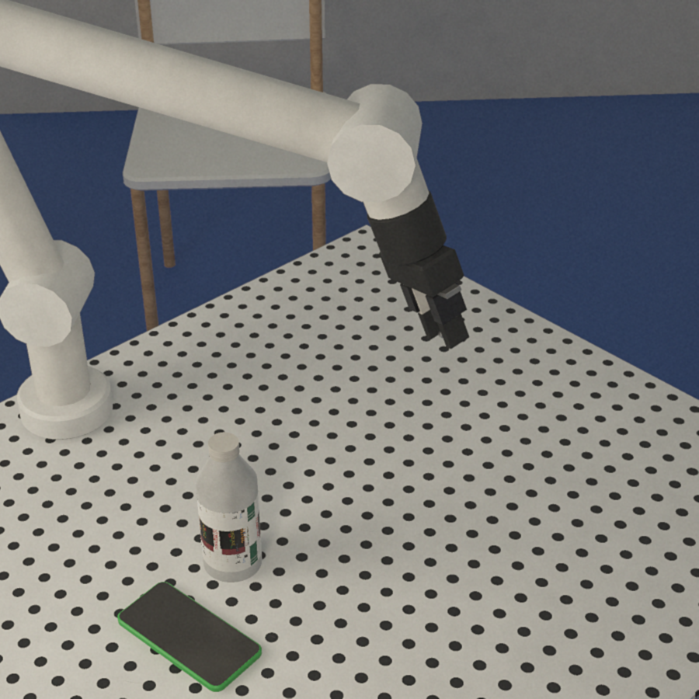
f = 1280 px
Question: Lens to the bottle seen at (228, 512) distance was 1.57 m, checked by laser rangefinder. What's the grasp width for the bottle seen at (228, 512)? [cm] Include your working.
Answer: Distance from the camera ≈ 157.0 cm (your figure)
Edge pixels: (198, 509), (258, 505)
Size in the image = sqrt((258 - 198)^2 + (509 - 505)^2) = 60 px
Real size = distance from the camera * size in the image / focal length = 157.0 * 60 / 1280 = 7.4 cm
